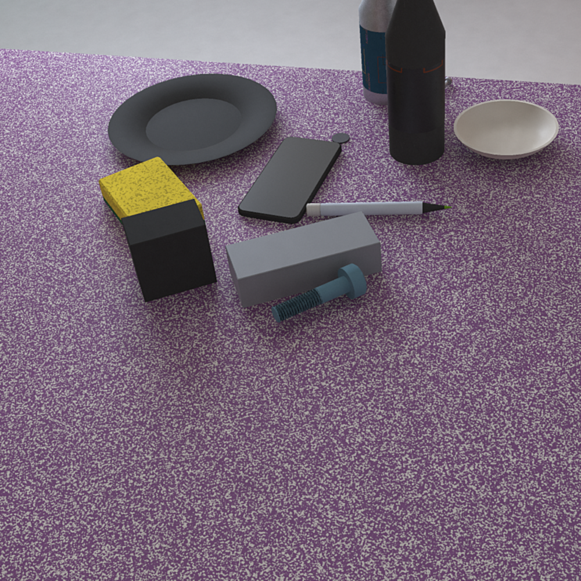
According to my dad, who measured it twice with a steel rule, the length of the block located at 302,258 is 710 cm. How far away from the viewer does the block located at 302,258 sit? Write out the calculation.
710 cm can't be right, so I'll go by the picture.
Actual span ≈ 13.9 cm
Edges: (231, 277), (378, 239)
Apparent span = √((378 - 231)² + (277 - 239)²) = 152 px
Focal length ≈ 950 px
Depth = focal length · actual span / apparent span = 950 · 13.9 / 152 = 86.9 cm
